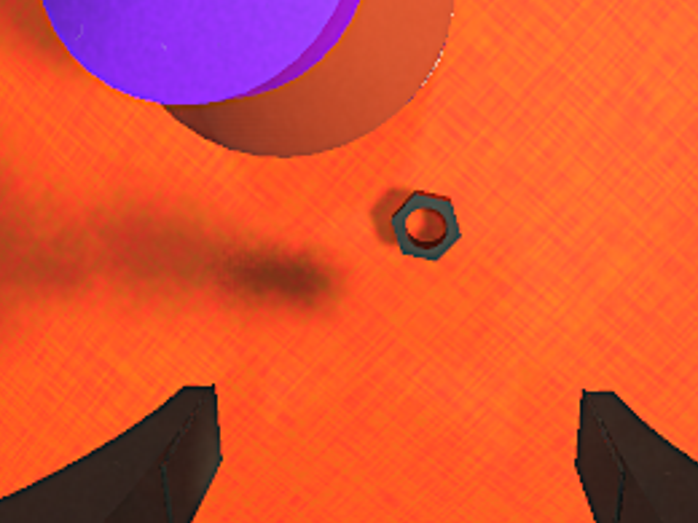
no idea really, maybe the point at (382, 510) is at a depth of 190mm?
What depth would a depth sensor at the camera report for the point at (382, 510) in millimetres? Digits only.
230
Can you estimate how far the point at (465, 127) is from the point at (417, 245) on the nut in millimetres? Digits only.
33
